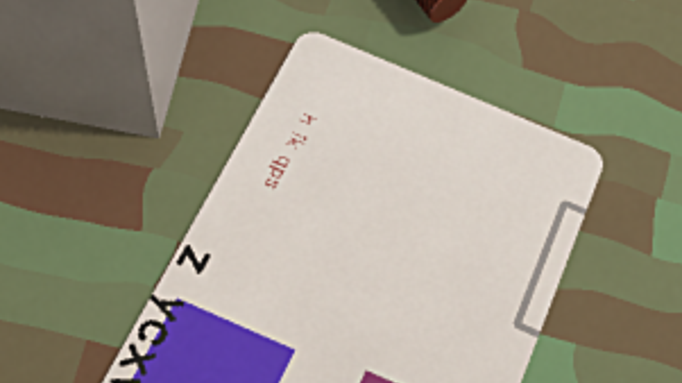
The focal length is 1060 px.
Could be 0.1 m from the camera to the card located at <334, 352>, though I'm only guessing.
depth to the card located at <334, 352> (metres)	0.15
